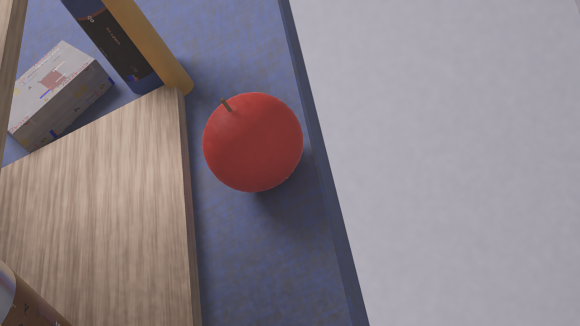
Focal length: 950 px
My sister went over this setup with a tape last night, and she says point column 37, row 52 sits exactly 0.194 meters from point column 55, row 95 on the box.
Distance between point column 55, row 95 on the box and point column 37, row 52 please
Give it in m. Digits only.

0.194

